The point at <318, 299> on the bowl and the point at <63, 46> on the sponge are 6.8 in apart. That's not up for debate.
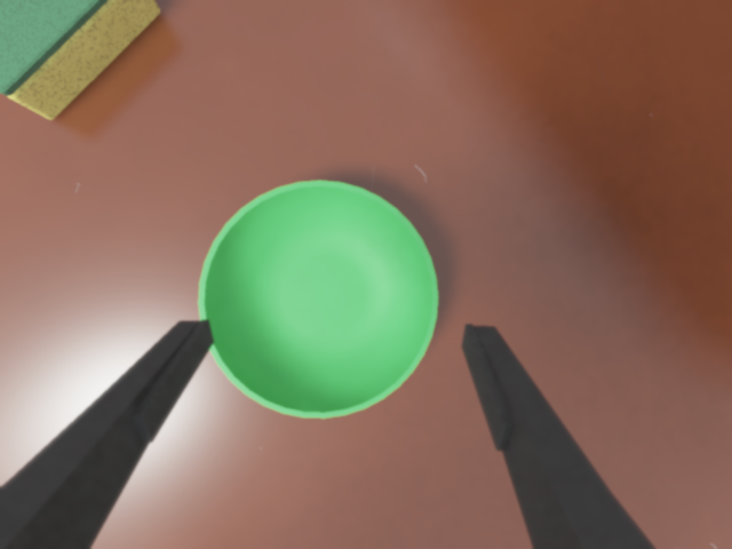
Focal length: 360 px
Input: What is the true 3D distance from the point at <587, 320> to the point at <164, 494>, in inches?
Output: 10.8
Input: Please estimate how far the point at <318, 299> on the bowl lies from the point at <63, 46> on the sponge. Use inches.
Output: 6.8
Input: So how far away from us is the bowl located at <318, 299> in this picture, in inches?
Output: 8.2
